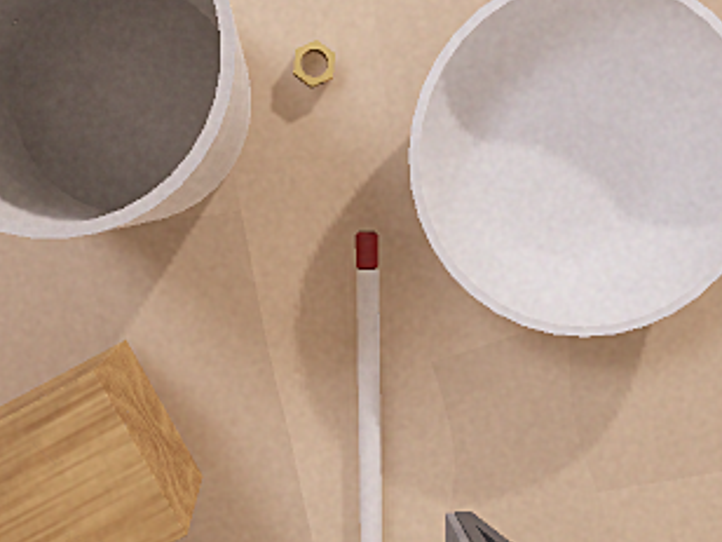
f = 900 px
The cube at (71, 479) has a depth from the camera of 10 inches.
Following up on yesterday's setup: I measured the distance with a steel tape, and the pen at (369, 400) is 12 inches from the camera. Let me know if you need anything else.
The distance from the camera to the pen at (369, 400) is 12 inches.
